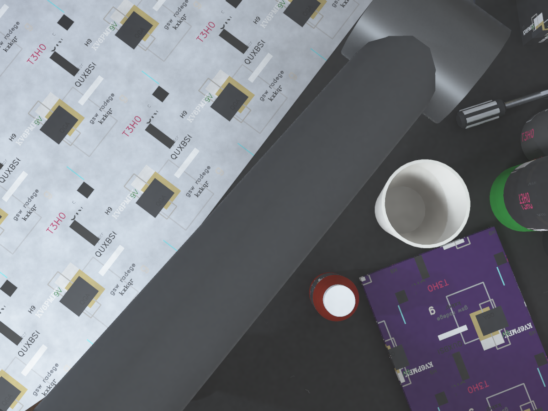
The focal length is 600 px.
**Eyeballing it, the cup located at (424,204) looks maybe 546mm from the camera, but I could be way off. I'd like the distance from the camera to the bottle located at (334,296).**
Maybe 581mm.

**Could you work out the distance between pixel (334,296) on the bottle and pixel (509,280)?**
approx 223mm

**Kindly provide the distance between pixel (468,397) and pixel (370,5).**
479mm

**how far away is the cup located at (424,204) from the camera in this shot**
It's 681mm away.

